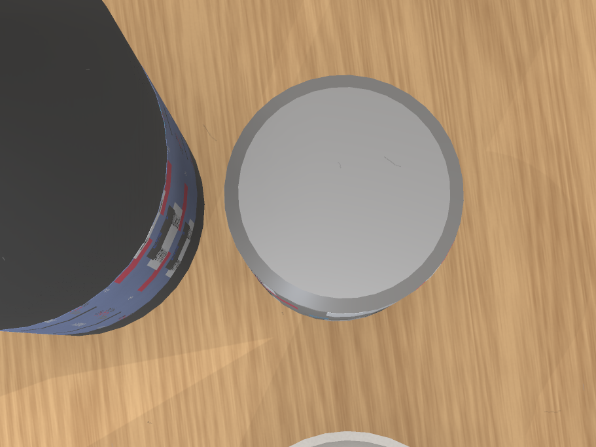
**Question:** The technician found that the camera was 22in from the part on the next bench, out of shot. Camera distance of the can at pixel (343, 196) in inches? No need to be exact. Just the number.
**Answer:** 19

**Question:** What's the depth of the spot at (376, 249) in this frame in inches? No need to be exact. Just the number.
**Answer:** 19

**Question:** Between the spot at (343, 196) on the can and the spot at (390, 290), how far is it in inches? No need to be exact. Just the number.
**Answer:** 1

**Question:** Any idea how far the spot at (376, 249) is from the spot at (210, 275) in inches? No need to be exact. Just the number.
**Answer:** 5

